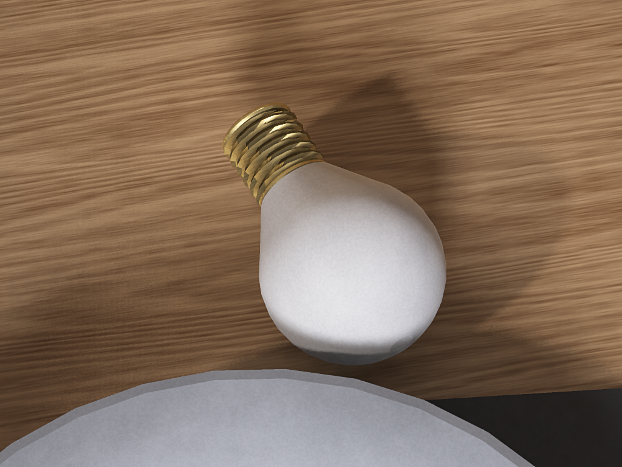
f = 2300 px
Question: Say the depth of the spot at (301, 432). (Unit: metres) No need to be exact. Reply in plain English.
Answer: Roughly 0.68 m from the viewpoint.

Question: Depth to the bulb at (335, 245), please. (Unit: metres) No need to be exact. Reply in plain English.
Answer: 0.68 m or so.

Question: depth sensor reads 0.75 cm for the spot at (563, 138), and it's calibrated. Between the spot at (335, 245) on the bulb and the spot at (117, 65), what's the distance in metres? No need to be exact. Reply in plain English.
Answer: Roughly 0.14 m.

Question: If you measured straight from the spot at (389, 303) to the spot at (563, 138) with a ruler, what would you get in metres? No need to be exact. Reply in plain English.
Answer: About 0.11 m apart.

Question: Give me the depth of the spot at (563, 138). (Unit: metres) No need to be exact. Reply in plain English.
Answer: Roughly 0.75 m. The 0.75 cm figure must have the wrong number or unit.

